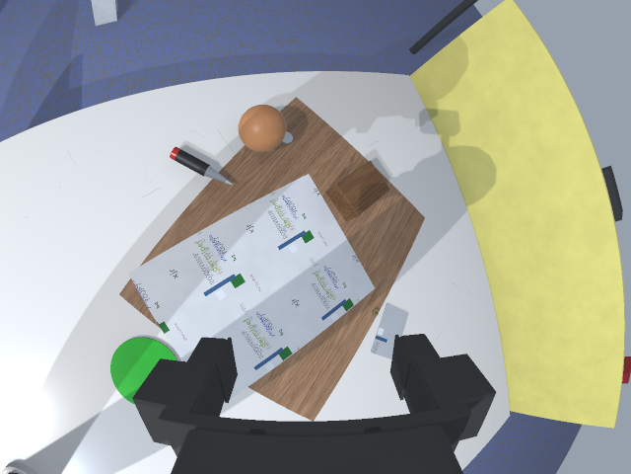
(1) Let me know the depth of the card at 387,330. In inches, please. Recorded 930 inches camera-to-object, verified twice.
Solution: I think there's been a mix-up: it looks like 18 inches, not 930 inches.
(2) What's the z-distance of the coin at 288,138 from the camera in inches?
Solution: Approximately 17.3 inches
